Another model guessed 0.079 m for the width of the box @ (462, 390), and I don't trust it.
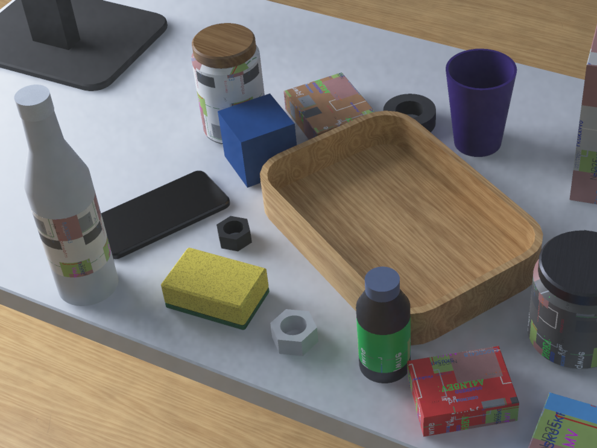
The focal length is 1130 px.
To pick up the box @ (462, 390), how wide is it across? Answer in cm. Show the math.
Depth ≈ 97.8 cm
Edge pixels: (413, 399), (511, 382)
Size in pixels = √((511 − 413)² + (399 − 382)²) = 99 px
Physical size = depth × size in pixels / focal length = 97.8 × 99 / 1130 = 8.6 cm
